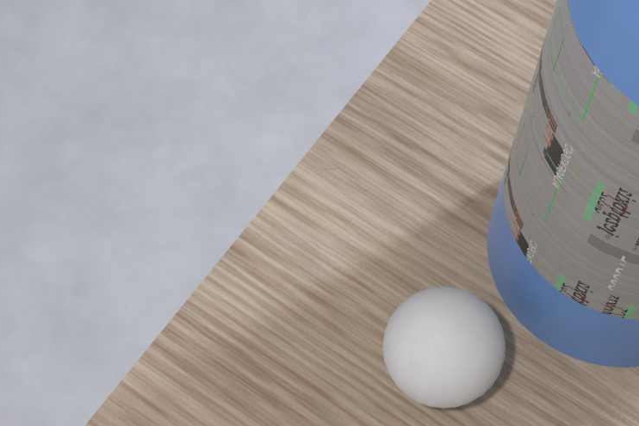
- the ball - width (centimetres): 4
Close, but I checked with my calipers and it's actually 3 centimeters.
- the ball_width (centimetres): 3
